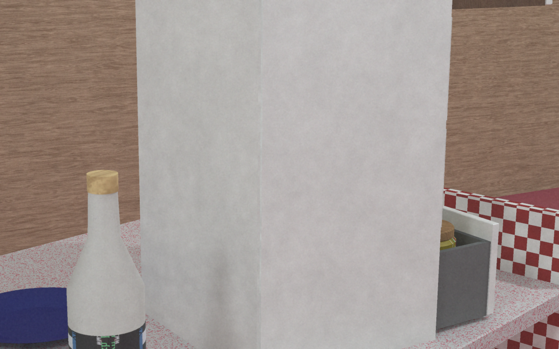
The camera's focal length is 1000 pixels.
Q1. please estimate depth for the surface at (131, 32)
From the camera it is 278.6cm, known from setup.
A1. 278.6cm

